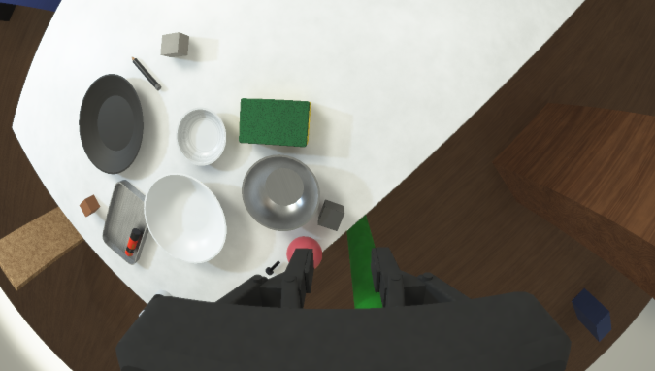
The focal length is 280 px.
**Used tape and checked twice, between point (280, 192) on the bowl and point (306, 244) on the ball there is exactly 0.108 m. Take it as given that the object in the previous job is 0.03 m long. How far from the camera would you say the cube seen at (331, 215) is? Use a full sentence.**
The depth at the cube seen at (331, 215) is 0.503 m.

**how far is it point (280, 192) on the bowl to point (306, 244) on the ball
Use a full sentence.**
Measured in 3D, the distance from point (280, 192) on the bowl to point (306, 244) on the ball is 0.108 m.

